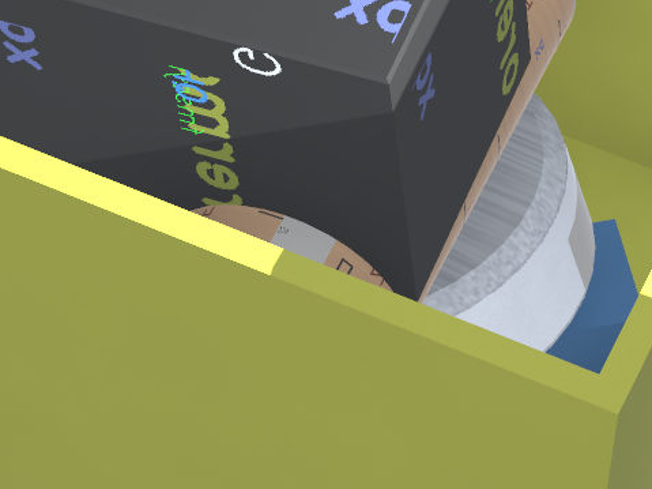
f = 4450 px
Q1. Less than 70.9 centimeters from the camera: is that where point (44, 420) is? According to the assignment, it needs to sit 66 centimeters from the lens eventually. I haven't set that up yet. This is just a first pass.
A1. No

